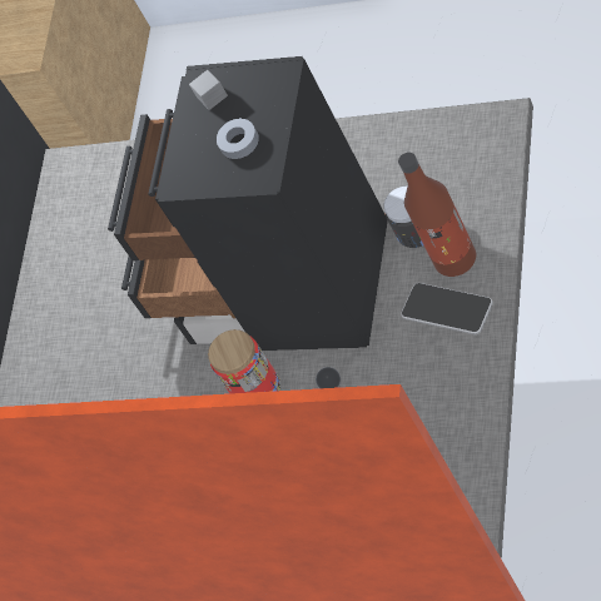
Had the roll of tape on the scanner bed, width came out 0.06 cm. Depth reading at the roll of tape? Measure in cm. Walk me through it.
0.06 cm can't be right, so I'll go by the picture.
Real size ≈ 6.3 cm
Opposite edges: (219, 147), (255, 129)
Size in pixels = √((255 - 219)² + (147 - 129)²) = 40 px
Focal length ≈ 2120 px
Depth = focal length · real size / size in pixels = 2120 · 6.3 / 40 = 333.9 cm
